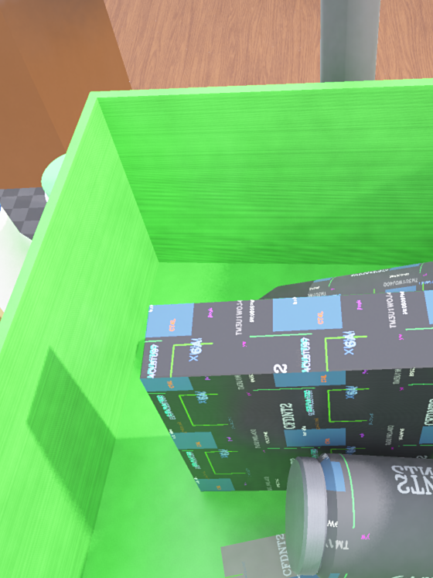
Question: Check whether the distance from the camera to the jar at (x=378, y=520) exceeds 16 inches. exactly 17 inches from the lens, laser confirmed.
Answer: yes

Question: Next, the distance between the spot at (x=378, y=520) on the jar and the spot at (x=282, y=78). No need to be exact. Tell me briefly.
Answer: 88 inches

